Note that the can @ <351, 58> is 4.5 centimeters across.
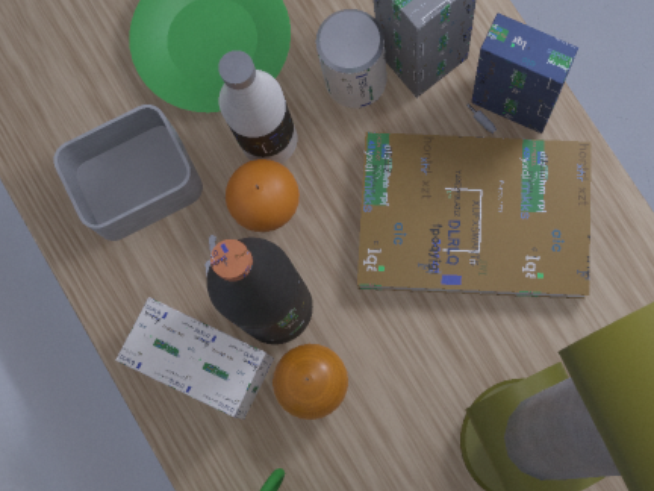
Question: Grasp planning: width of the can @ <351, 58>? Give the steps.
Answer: Physical size ~ 4.5 cm, as given
No estimate is needed, so the answer is 4.5 cm.
